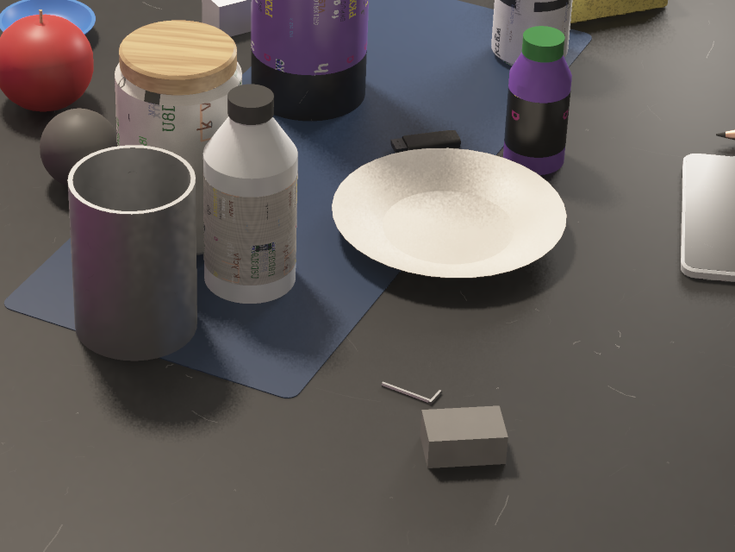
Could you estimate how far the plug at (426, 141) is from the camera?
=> 1.75 m
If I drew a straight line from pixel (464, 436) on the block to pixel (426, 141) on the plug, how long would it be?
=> 0.36 m
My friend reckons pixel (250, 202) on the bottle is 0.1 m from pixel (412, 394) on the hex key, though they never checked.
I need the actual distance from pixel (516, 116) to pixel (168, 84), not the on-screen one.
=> 0.29 m
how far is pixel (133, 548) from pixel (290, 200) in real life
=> 0.29 m
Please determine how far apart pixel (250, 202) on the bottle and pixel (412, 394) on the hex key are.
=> 0.17 m
